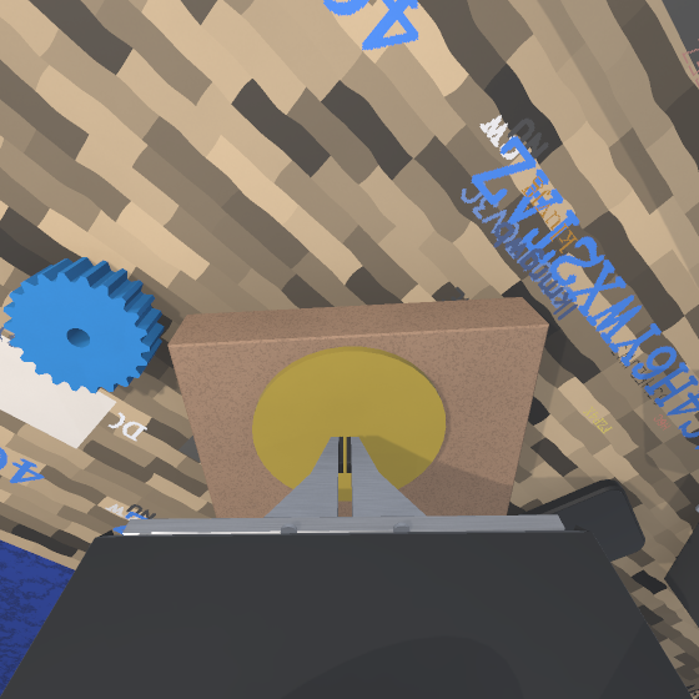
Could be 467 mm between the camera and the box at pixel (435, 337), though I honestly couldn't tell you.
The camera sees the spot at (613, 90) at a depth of 159 mm.
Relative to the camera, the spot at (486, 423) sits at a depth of 198 mm.
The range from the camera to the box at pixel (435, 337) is 174 mm.
